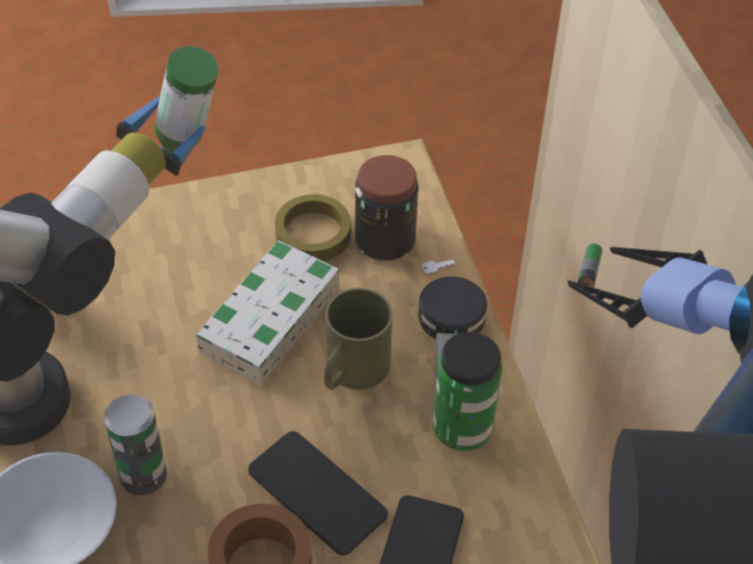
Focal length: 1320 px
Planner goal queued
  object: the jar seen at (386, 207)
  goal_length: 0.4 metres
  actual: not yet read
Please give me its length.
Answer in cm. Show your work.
Depth ≈ 167.5 cm
Edges: (386, 155), (386, 259)
Apparent size = 259 - 155 = 104 px
Real size = depth × apparent size / focal length = 167.5 × 104 / 1320 = 13.2 cm
